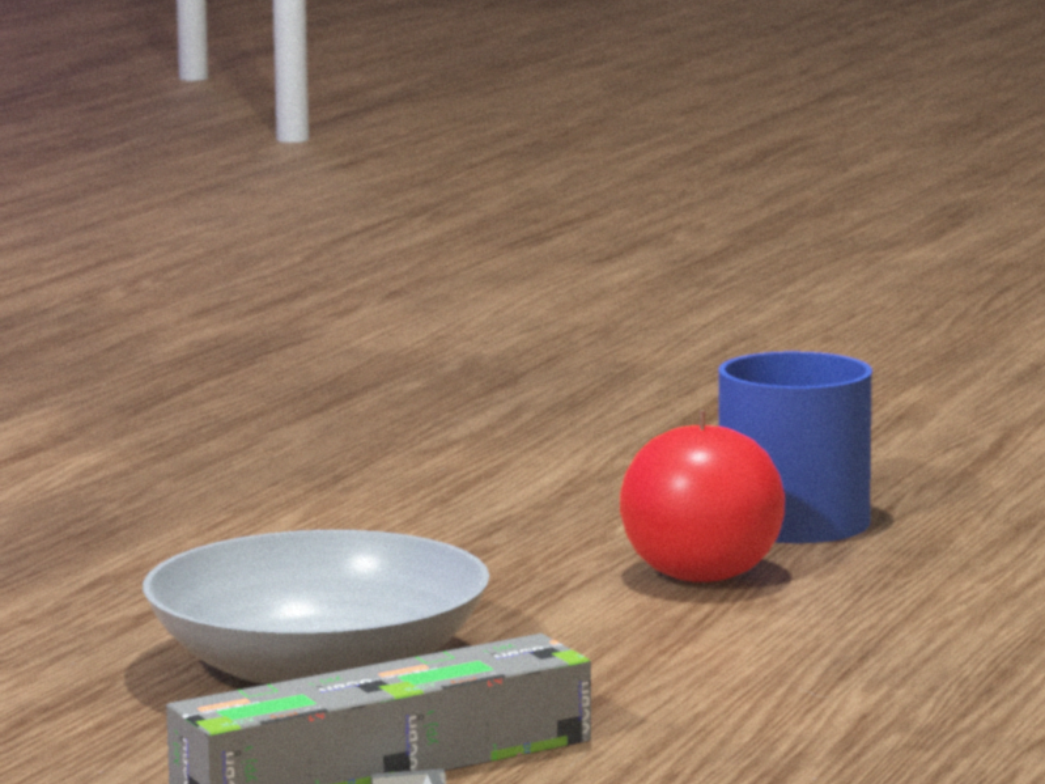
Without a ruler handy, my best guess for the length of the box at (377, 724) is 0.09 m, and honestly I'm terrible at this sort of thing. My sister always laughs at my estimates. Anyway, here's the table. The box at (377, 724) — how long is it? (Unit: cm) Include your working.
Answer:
Distance ~ 142.9 cm
Edges: (169, 765), (590, 685)
Size in pixels = sqrt((590 - 169)**2 + (765 - 685)**2) = 429 px
Focal length ~ 3360 px
True size = distance * size in pixels / focal length = 142.9 * 429 / 3360 = 18.2 cm
